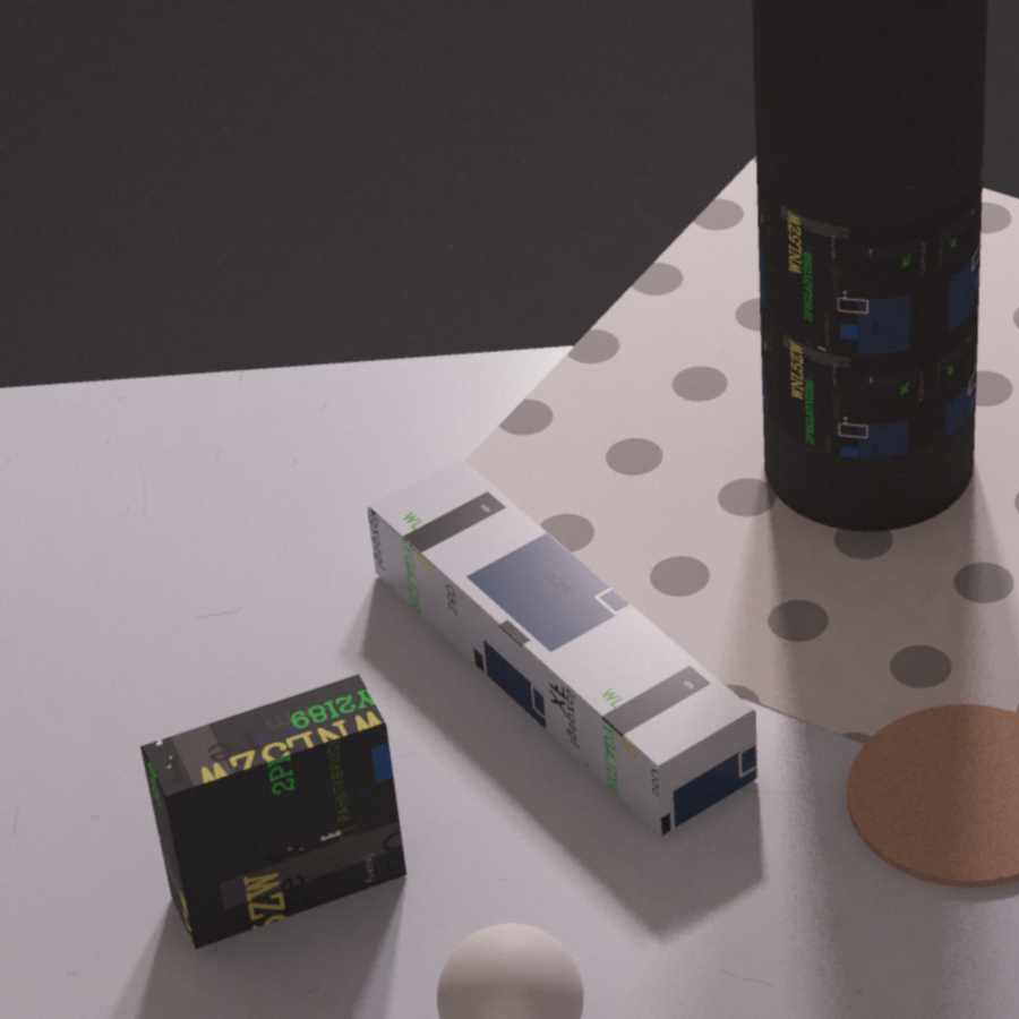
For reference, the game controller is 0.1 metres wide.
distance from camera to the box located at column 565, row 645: 1.3 metres.
